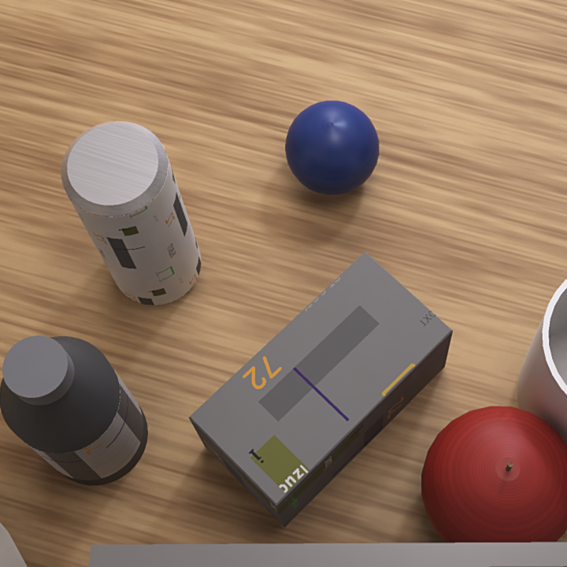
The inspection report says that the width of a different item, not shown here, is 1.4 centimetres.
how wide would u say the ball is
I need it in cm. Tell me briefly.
I'd say 5.5 centimetres.

